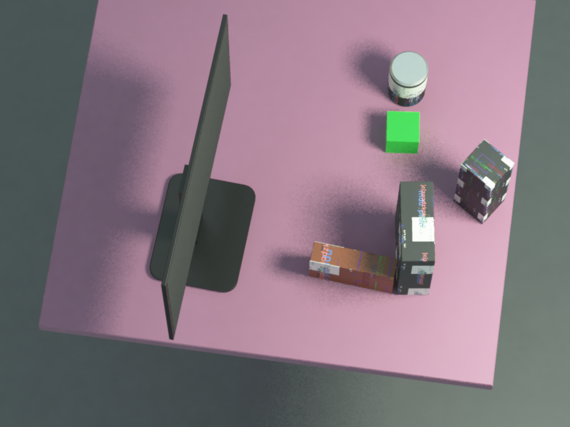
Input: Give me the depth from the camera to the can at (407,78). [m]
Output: ~4.44 m.
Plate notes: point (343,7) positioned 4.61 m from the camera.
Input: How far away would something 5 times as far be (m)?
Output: 23.05 m.
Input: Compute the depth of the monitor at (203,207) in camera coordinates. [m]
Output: ~4.32 m.
